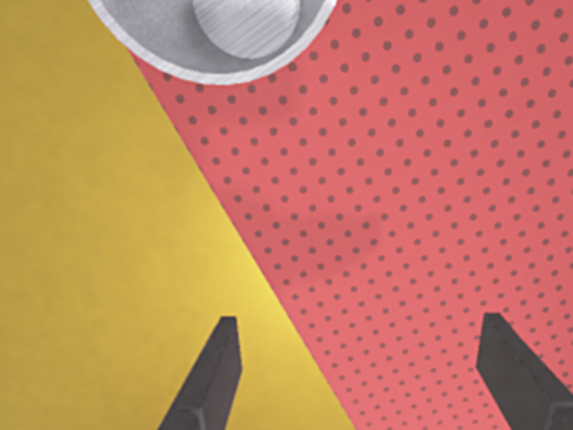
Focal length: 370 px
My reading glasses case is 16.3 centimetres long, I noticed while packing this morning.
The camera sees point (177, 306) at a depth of 121.1 centimetres.
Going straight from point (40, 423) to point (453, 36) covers 174.3 centimetres.
